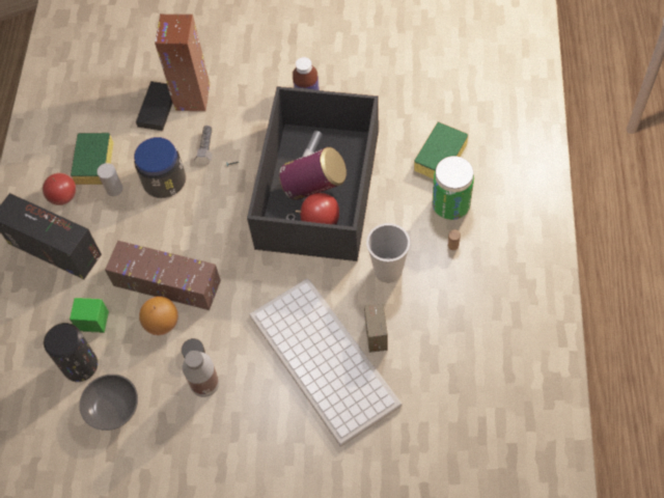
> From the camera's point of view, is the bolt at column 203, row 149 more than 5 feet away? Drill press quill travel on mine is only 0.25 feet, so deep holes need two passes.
yes
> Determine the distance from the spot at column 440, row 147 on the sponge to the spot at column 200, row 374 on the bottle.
approximately 2 feet
